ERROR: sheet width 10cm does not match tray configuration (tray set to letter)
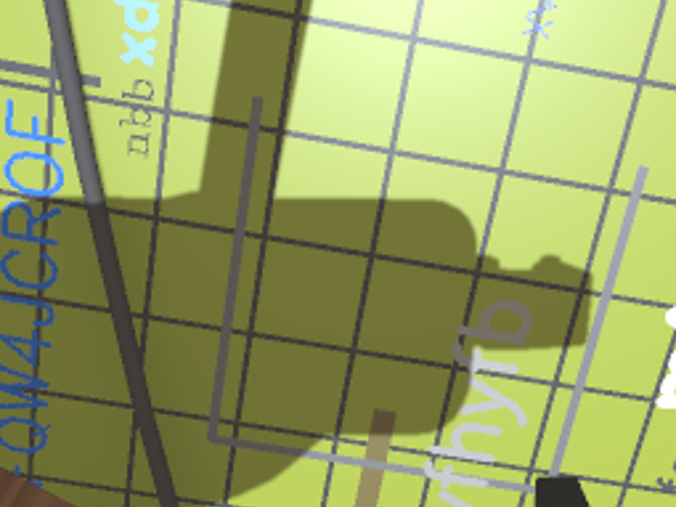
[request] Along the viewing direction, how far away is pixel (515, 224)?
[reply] about 23cm
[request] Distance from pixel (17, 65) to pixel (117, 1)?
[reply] about 3cm
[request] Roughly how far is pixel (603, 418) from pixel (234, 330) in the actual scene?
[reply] about 10cm
